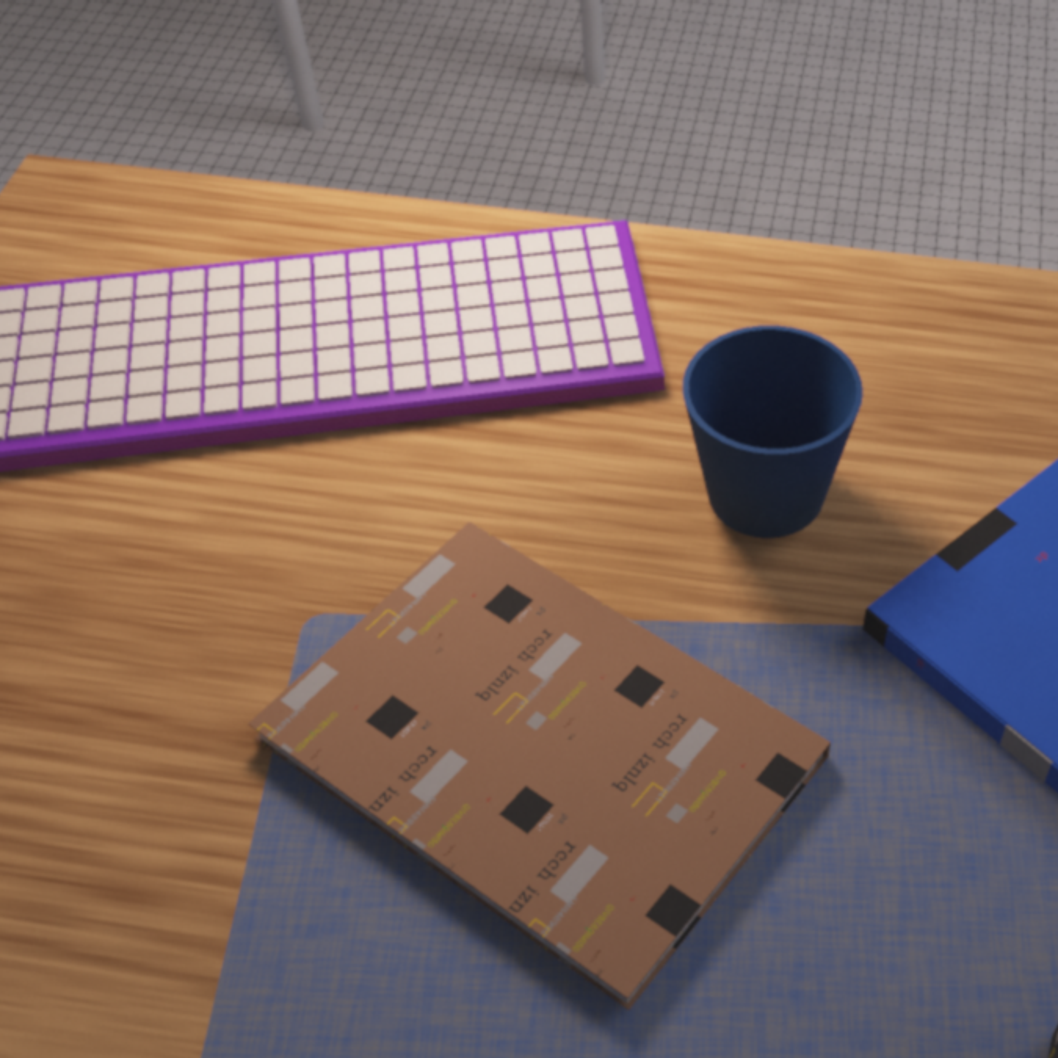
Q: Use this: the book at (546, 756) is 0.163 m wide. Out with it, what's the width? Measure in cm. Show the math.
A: Actual size = 16.3 cm, as given
There's nothing to calculate: the width is 16.3 cm.
